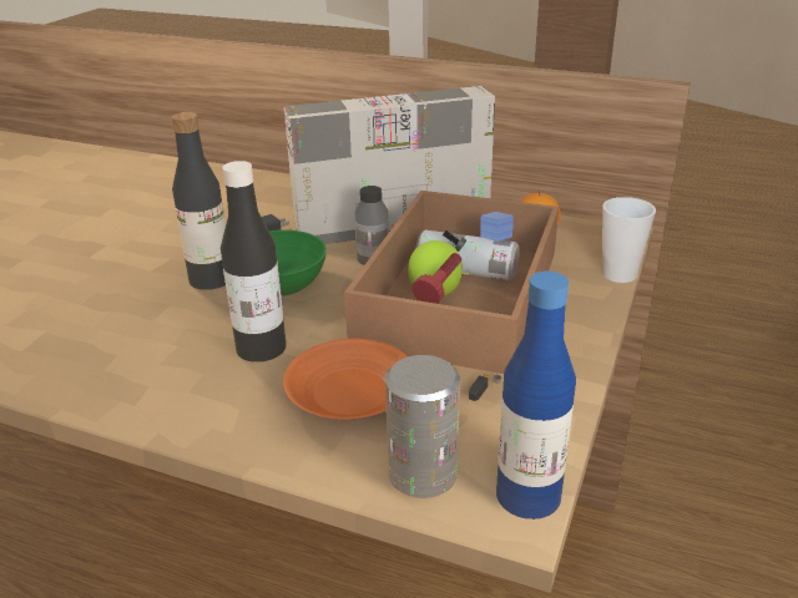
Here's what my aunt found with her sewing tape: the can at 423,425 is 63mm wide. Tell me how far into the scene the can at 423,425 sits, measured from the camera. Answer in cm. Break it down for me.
True span: about 6.3 cm (your figure)
Opposite edges: (387, 426), (458, 426)
Span in pixels = 458 - 387 = 71 px
Focal length: about 790 px
Depth = focal length * true span / span in pixels = 790 * 6.3 / 71 = 70.1 cm
